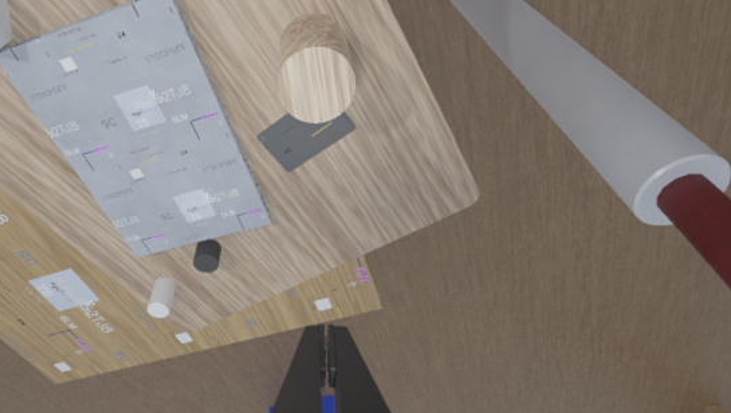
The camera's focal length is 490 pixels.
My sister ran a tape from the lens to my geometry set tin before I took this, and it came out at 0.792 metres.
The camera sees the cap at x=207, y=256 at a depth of 0.532 metres.
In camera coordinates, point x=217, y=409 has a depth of 2.373 metres.
